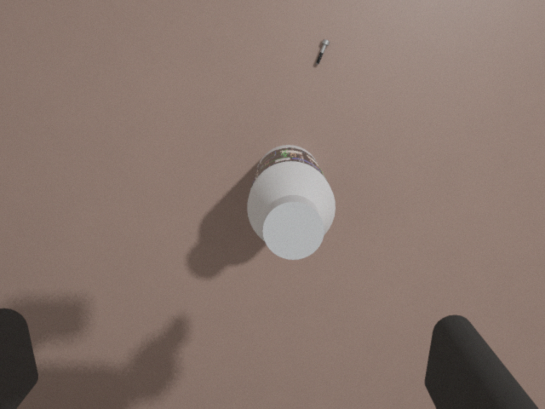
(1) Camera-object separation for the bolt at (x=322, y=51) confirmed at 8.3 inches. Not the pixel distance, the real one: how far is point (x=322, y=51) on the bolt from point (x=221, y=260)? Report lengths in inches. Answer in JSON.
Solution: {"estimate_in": 5.4}
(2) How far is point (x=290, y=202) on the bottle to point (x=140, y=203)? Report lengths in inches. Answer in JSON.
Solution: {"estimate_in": 5.2}
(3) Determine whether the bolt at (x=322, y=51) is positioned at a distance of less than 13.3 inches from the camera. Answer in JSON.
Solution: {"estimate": true}
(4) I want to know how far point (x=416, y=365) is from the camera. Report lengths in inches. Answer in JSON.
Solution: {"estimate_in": 10.6}
